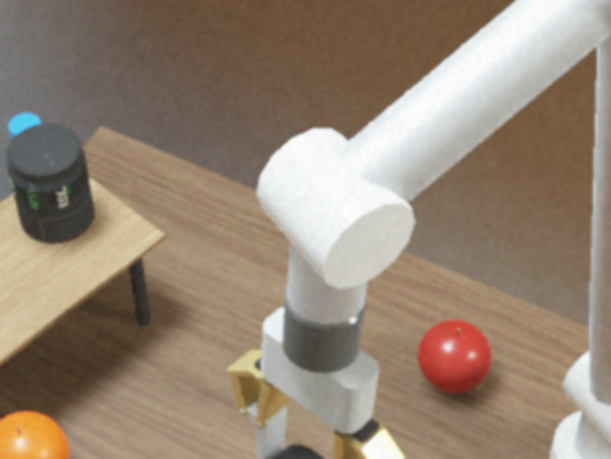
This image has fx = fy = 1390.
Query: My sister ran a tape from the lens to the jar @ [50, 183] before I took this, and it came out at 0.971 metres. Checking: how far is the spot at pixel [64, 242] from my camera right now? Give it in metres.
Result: 1.017
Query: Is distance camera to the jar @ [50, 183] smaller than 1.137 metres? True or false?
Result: true
